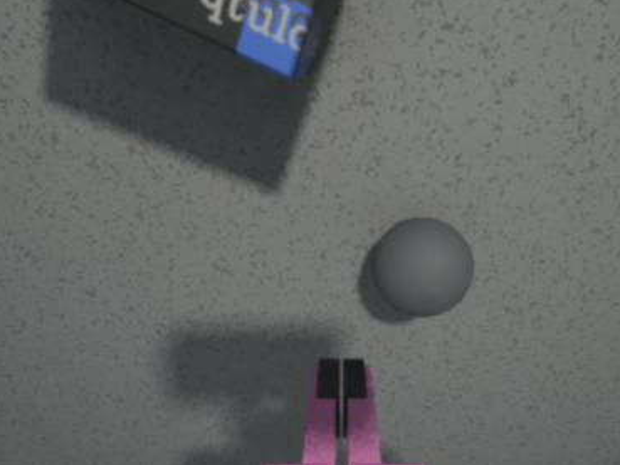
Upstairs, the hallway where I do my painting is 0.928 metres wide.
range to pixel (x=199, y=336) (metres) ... 0.205
